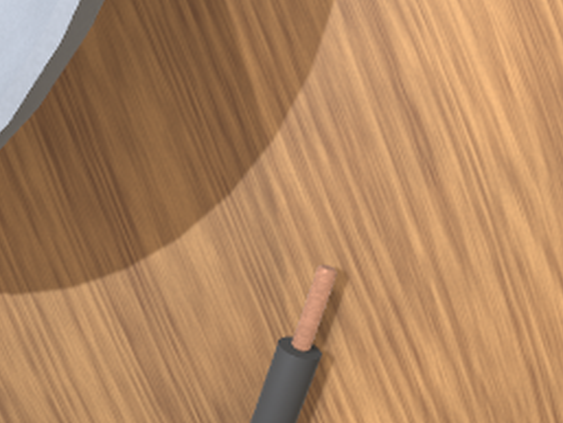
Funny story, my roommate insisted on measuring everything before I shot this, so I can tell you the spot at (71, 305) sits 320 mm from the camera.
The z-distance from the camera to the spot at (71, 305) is 320 mm.
